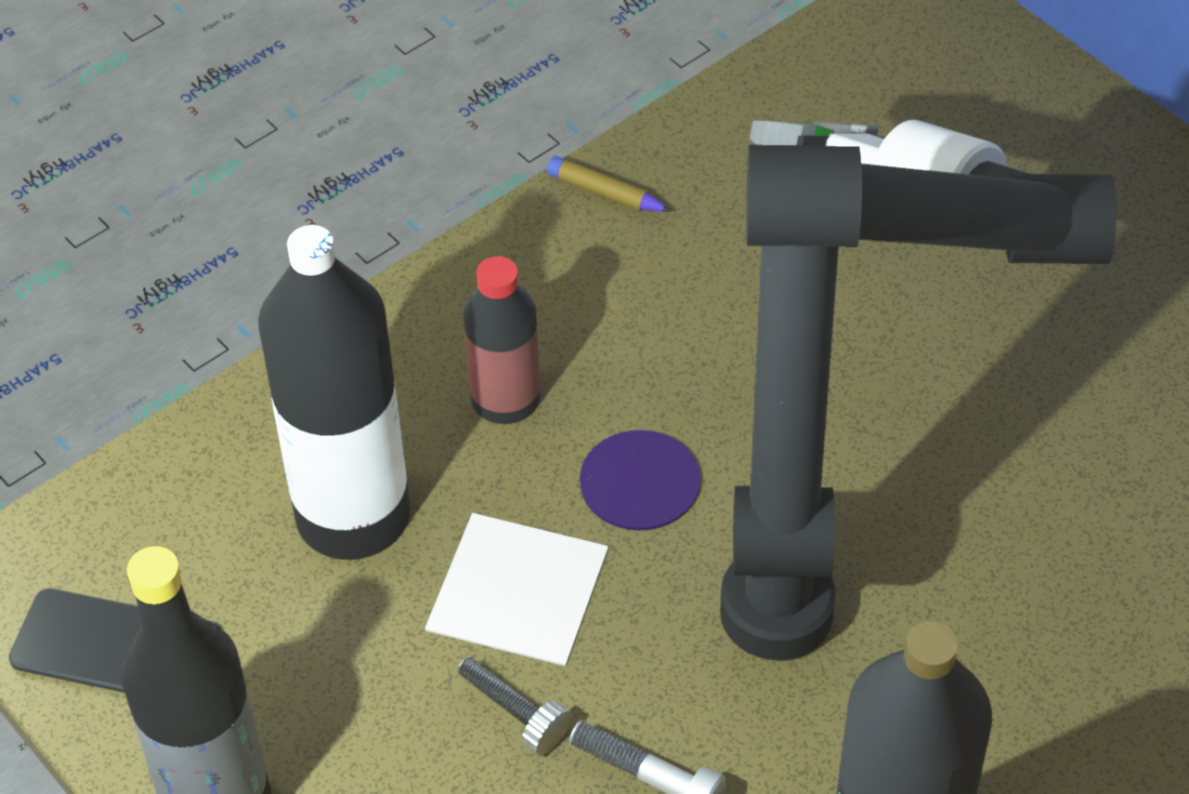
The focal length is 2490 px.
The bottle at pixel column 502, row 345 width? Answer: 5 cm
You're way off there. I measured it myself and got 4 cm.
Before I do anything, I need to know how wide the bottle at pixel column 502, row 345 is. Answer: 4 cm
